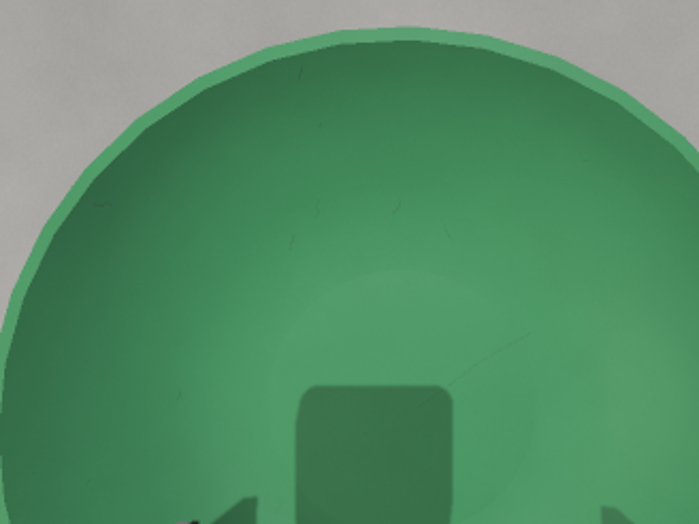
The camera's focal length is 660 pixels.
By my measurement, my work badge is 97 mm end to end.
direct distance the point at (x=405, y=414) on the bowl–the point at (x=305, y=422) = 29 mm
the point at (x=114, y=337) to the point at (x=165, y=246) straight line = 27 mm
